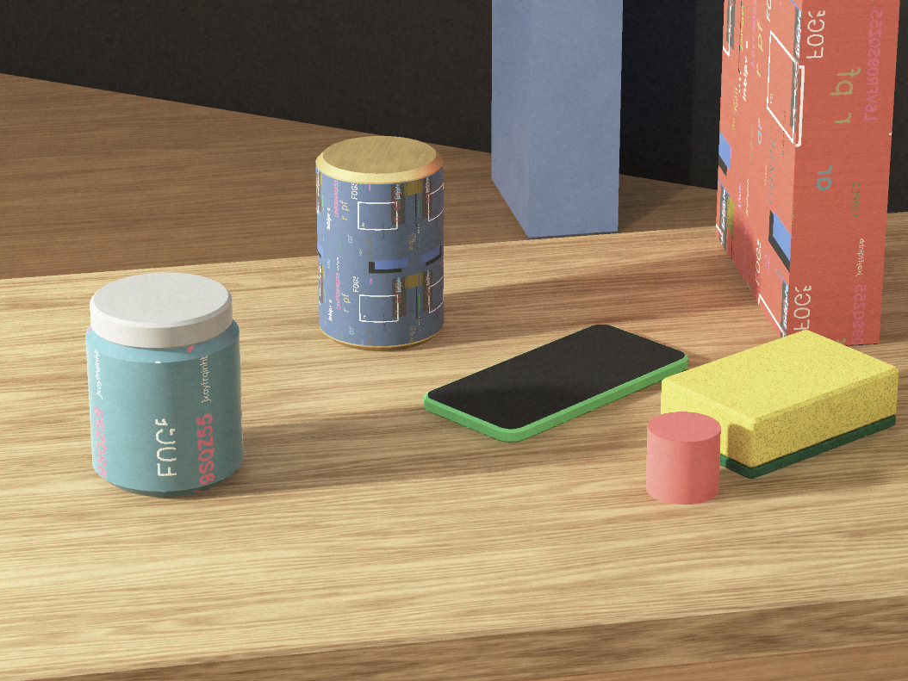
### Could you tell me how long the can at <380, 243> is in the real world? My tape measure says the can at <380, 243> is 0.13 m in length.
0.13 m

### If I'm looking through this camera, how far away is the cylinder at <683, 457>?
1.59 m

